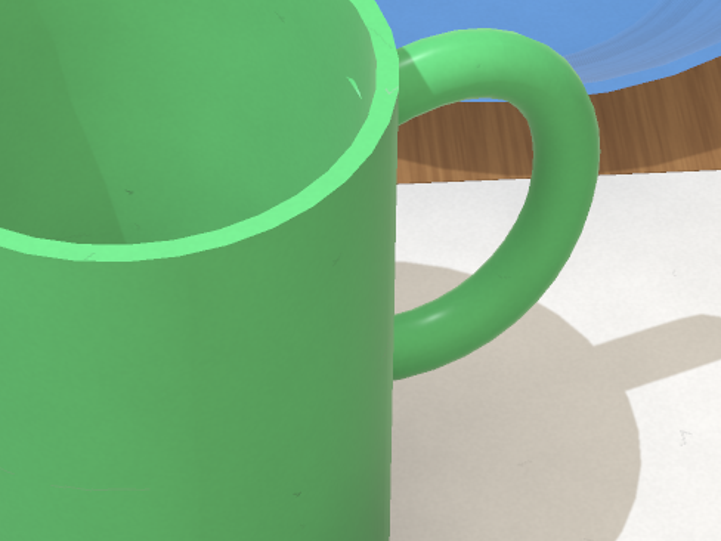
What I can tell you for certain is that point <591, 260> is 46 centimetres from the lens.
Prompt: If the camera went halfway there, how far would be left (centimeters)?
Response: It works out to 23 centimetres.

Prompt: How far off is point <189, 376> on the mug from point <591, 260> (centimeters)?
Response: I get 13.1 centimetres.

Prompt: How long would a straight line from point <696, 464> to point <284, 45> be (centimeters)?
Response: Straight line: 9.9 centimetres.

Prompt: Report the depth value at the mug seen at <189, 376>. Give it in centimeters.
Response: Depth: 34.5 centimetres.

